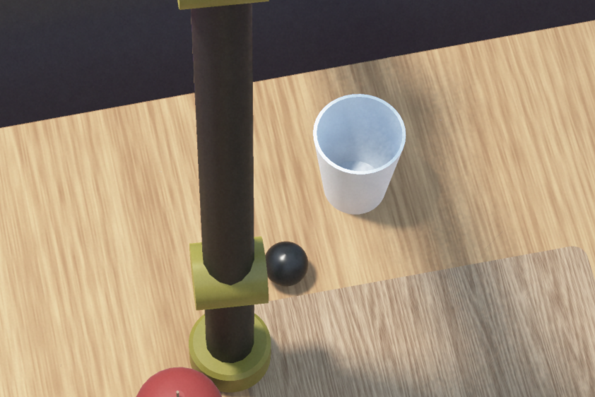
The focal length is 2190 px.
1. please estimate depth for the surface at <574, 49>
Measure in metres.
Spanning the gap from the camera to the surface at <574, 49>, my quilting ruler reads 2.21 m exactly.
2.21 m
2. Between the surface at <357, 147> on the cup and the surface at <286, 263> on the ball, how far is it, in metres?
0.15 m
